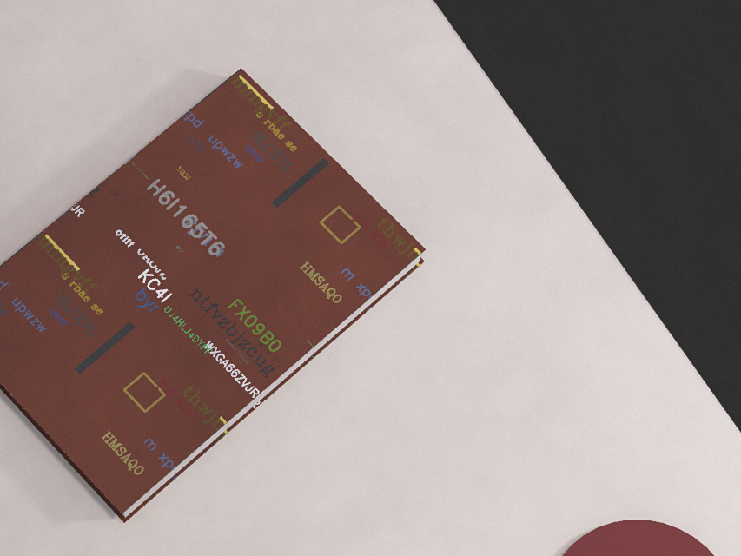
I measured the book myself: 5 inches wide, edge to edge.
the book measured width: 5 inches
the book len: 7 inches
